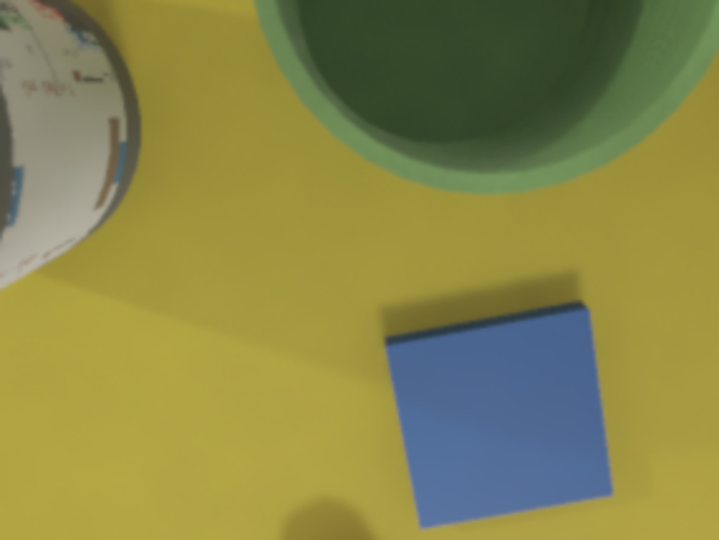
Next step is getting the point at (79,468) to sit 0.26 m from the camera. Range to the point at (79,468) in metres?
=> It's roughly 0.227 m from the lens.
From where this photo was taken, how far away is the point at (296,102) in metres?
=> Estimated at 0.21 m.
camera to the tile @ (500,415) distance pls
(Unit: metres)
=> 0.216 m.
